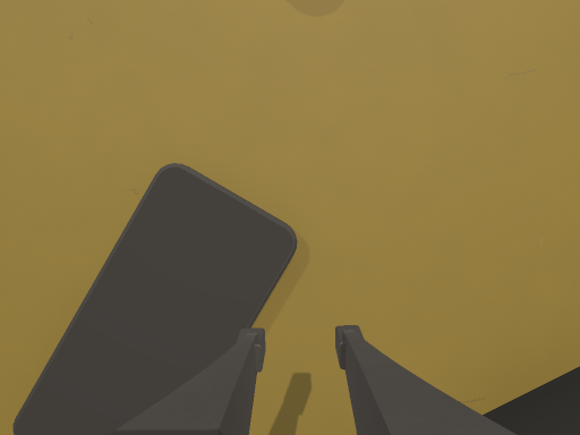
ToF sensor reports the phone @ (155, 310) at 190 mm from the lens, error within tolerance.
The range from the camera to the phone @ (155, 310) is 190 mm.
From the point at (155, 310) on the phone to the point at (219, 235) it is 43 mm.
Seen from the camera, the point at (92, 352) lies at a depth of 191 mm.
